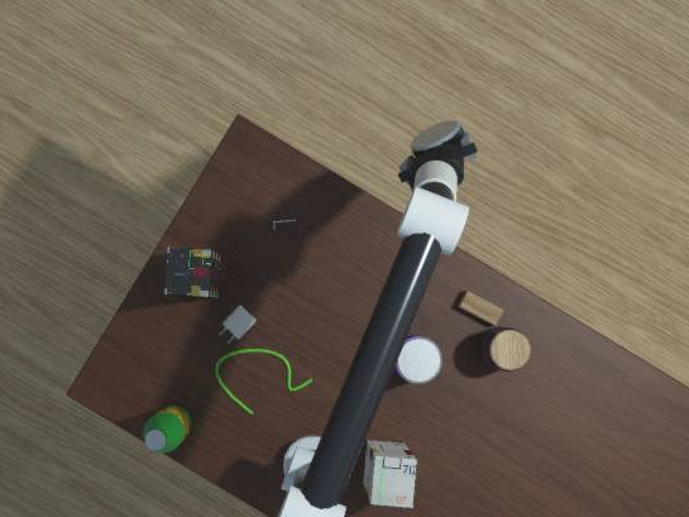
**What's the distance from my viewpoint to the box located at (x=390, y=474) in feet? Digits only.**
5.7

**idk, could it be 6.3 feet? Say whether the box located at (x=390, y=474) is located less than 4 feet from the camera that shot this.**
no

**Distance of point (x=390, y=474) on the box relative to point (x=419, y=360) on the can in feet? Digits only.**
0.6

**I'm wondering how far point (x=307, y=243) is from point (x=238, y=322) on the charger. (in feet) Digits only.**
0.6

